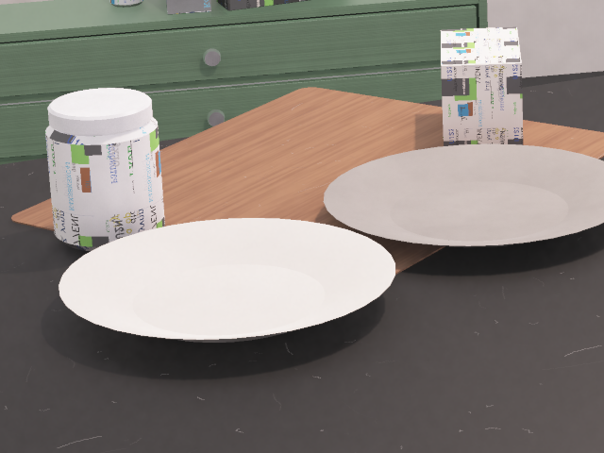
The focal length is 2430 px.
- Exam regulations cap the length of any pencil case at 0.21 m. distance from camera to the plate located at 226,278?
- 1.73 m
